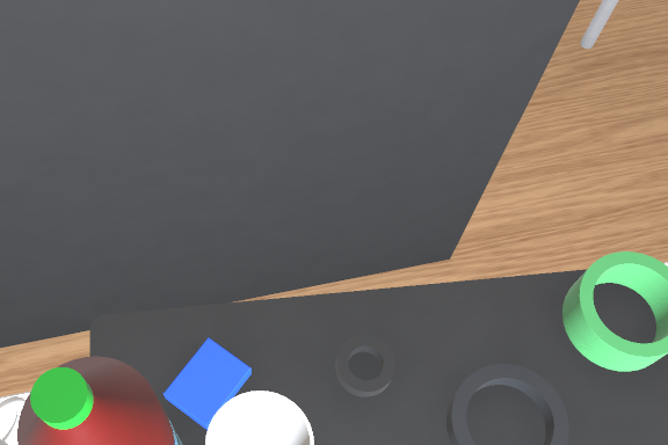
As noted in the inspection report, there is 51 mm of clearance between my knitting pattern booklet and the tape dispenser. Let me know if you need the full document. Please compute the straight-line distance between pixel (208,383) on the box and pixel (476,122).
575 mm
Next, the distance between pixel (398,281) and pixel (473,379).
823 mm
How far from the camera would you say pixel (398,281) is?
1558 mm
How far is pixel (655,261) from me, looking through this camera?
773 mm
